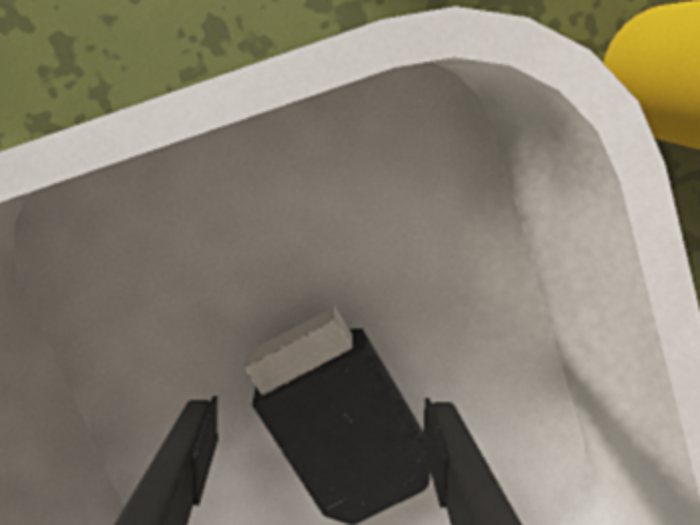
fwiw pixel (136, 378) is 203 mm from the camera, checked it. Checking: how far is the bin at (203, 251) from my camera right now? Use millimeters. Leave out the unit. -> 190
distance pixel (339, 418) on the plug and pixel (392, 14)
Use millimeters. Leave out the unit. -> 117
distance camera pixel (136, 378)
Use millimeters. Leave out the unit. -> 203
